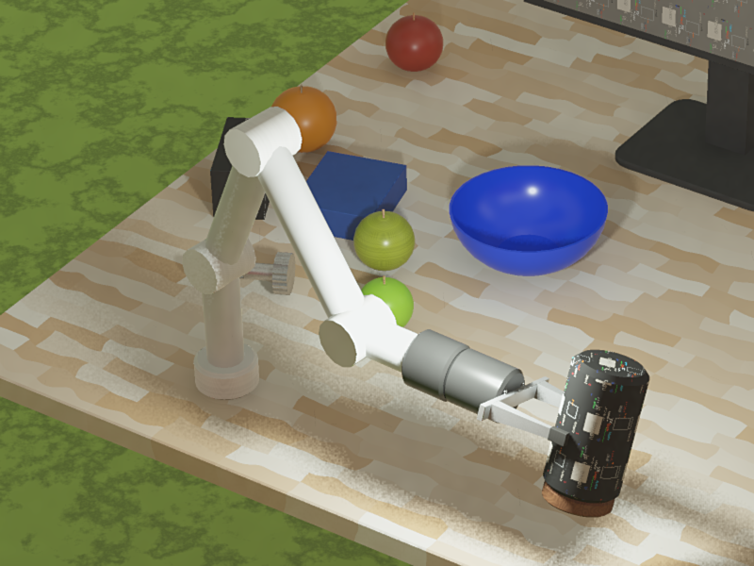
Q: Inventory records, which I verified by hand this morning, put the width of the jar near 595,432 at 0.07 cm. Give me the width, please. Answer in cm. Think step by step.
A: 0.07 cm can't be right, so I'll go by the picture.
Depth ≈ 281.3 cm
Edge pixels: (556, 423), (632, 443)
Span in pixels = sqrt((632 - 556)^2 + (443 - 423)^2) = 79 px
Focal length ≈ 2980 px
Physical span = depth * span in pixels / focal length = 281.3 * 79 / 2980 = 7.5 cm
